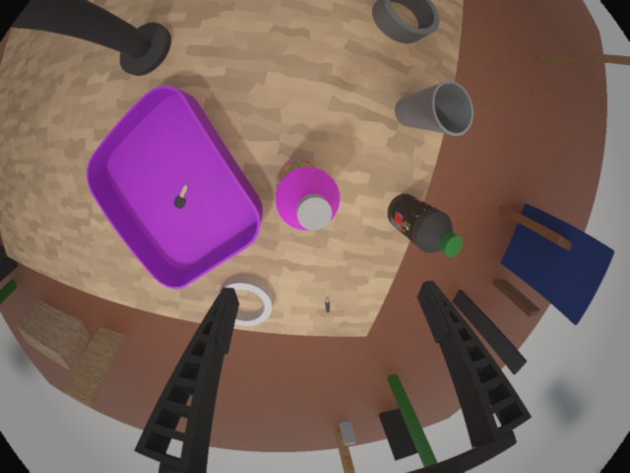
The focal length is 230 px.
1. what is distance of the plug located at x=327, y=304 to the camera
42.8 centimeters
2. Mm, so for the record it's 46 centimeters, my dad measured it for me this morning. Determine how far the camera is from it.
46 centimeters
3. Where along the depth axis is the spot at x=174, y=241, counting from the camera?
36.2 centimeters
